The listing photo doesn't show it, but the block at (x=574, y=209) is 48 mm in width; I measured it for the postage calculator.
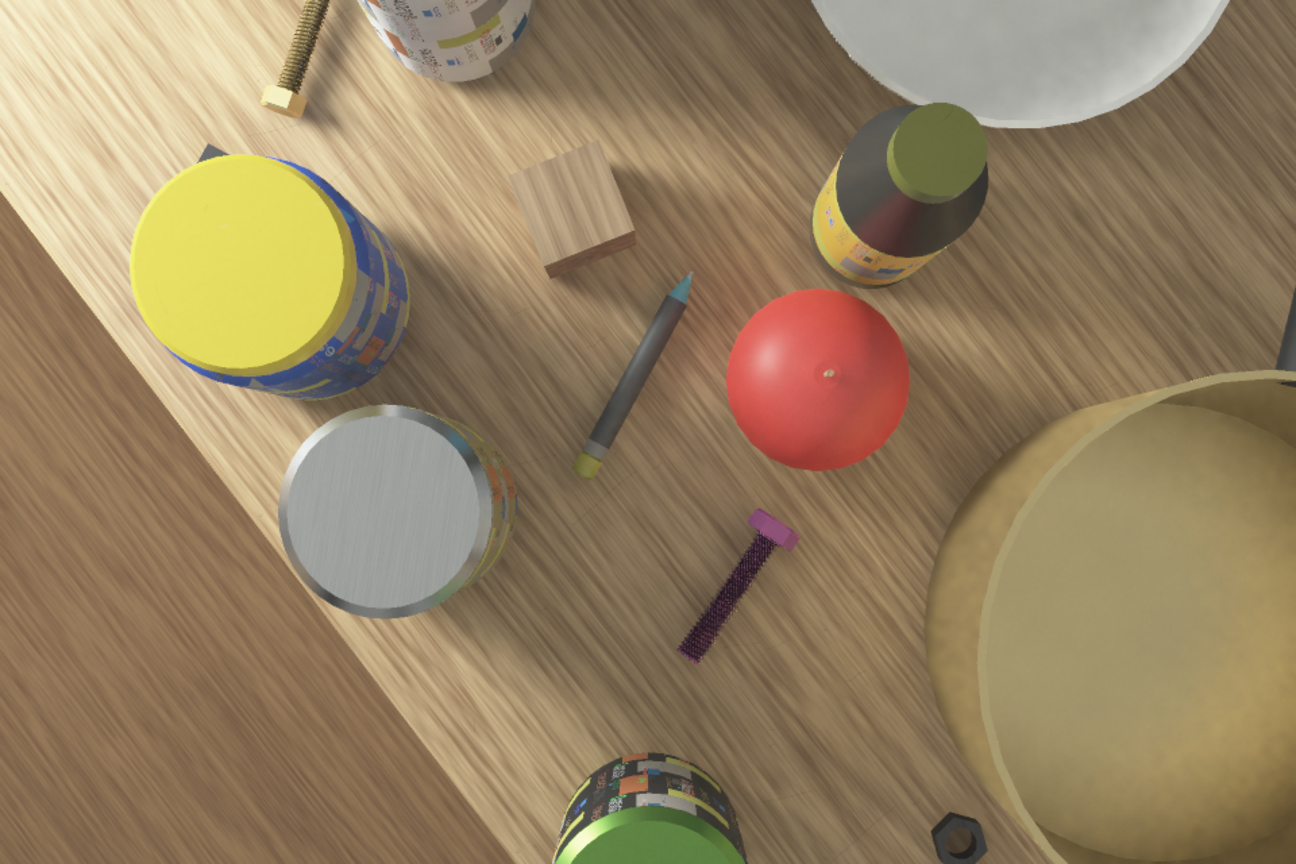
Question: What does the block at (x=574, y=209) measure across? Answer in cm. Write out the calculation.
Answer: Real span = 4.8 cm, as given
Answer: 4.8 cm
